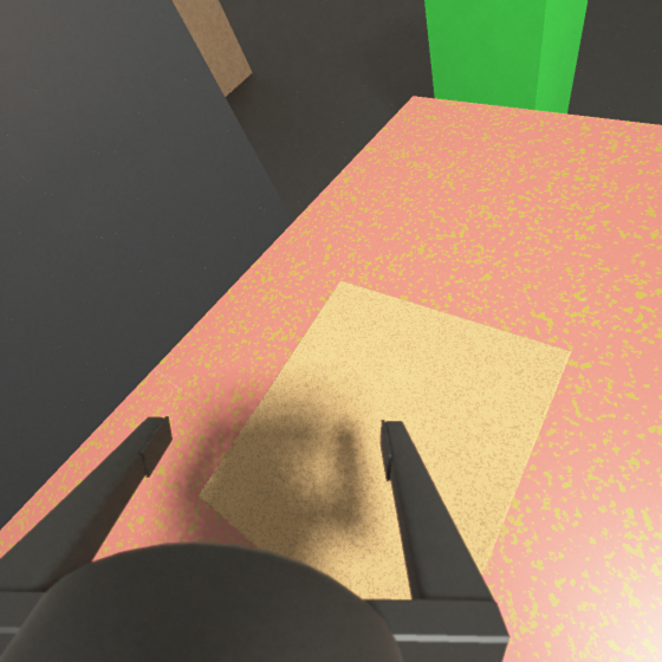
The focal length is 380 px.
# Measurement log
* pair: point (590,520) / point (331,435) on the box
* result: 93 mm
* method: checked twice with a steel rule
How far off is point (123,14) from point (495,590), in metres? 0.55 m
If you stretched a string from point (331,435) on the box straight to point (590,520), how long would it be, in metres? 0.093 m
